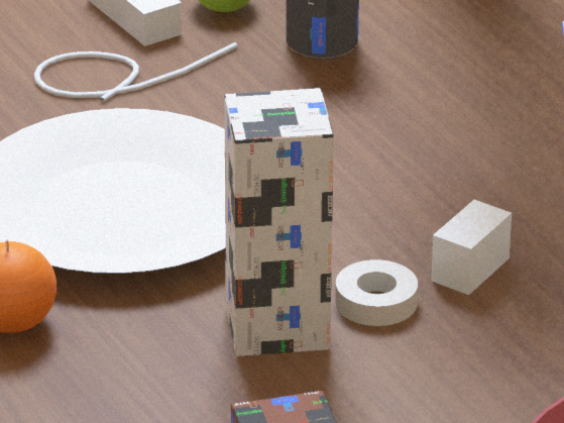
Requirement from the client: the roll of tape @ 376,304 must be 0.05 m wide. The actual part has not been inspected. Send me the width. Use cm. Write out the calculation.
Distance from the camera ≈ 243.6 cm
Edges: (336, 292), (417, 292)
Apparent size = 417 − 336 = 81 px
Focal length ≈ 3070 px
Real size = distance from the camera × apparent size ÷ focal length = 243.6 × 81 ÷ 3070 = 6.4 cm
